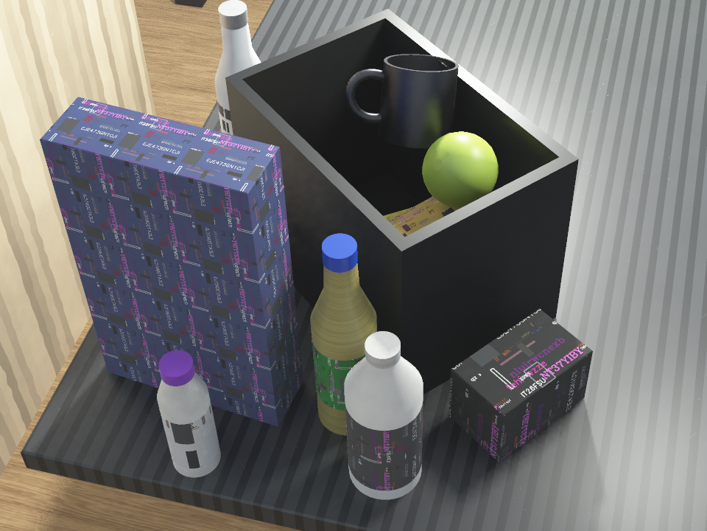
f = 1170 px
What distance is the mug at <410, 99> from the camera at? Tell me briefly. Looks like 1128mm.
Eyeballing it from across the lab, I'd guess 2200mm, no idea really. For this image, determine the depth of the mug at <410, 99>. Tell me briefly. I'd estimate 1128mm.
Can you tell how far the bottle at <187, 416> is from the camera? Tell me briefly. Depth: 1034mm.
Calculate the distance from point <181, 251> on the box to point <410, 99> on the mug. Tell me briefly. Around 281mm.
